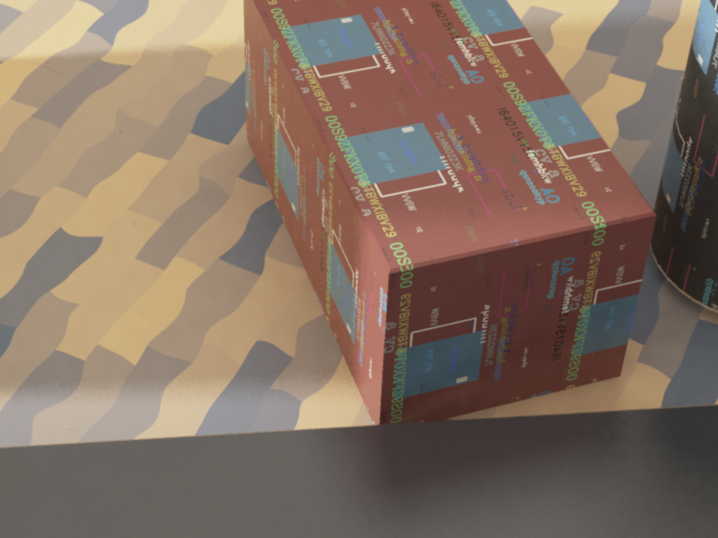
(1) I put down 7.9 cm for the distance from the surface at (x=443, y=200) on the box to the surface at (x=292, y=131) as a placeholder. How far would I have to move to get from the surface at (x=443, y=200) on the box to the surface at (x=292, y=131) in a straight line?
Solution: 6.9 cm.
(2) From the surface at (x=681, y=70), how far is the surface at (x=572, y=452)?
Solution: 19.7 cm.
